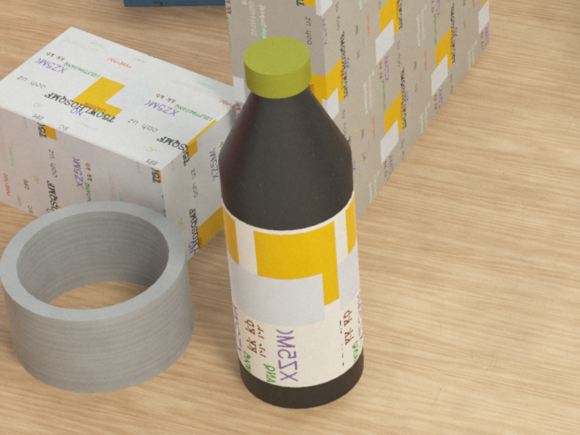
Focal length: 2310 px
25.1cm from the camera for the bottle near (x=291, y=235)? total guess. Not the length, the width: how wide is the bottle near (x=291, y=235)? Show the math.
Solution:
Depth ≈ 108.6 cm
Edges: (224, 226), (355, 218)
Size in pixels = √((355 - 224)² + (226 - 218)²) = 131 px
Actual size = depth × size in pixels / focal length = 108.6 × 131 / 2310 = 6.2 cm
